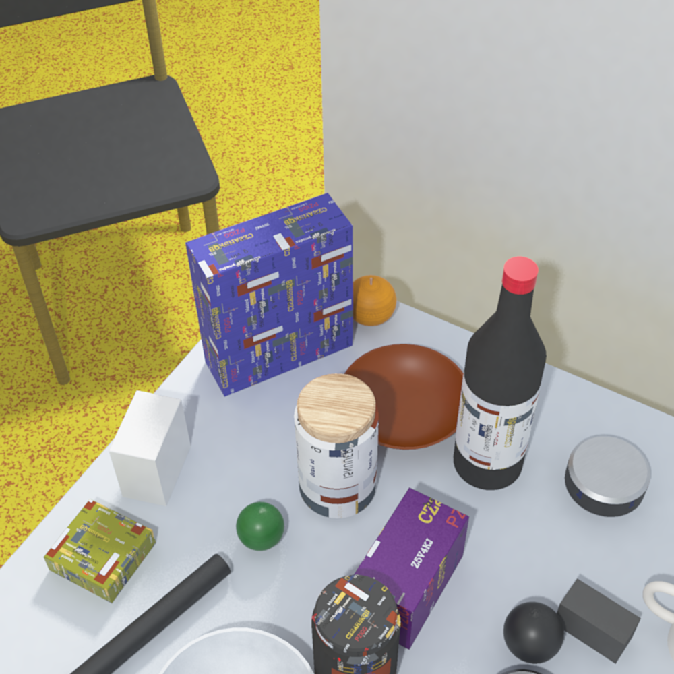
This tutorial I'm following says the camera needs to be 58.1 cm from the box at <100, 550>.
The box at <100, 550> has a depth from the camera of 107.1 cm.
